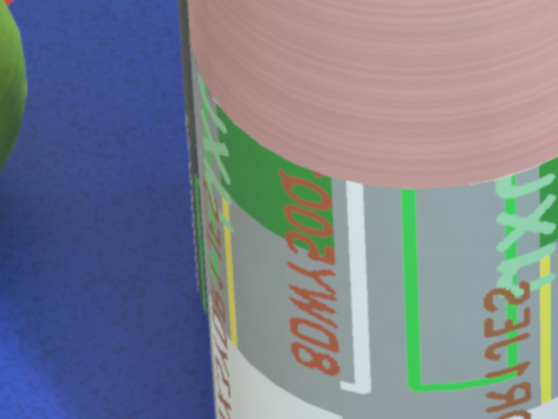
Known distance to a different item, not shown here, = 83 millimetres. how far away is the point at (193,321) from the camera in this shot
around 1178 millimetres
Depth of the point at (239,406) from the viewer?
around 1065 millimetres
